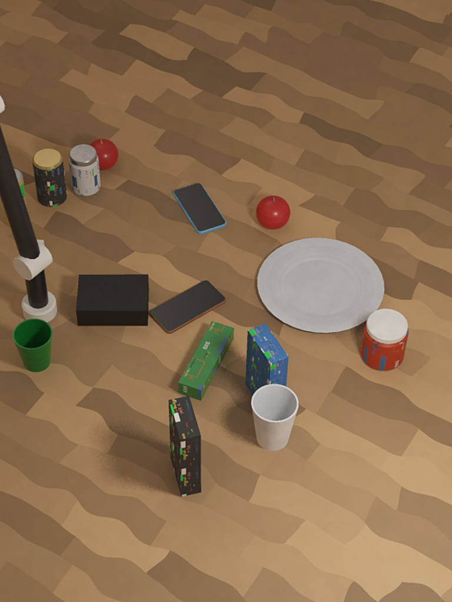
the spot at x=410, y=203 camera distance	2.87m
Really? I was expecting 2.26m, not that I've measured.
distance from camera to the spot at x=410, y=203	2.87m
